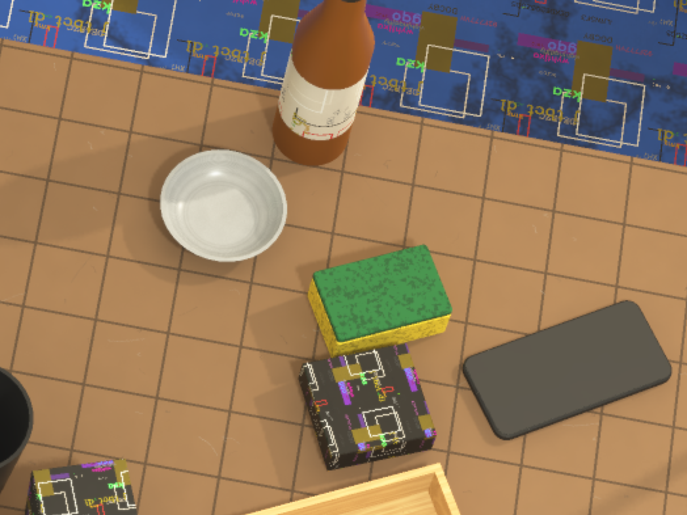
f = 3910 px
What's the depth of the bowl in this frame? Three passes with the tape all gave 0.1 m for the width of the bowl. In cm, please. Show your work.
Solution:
Physical size = 10.0 cm (given)
Edge pixels: (180, 162), (267, 248)
Size in pixels = √((267 − 180)² + (248 − 162)²) = 122 px
Distance from the camera = focal length × physical size / size in pixels = 3910 × 10.0 / 122 = 320.5 cm
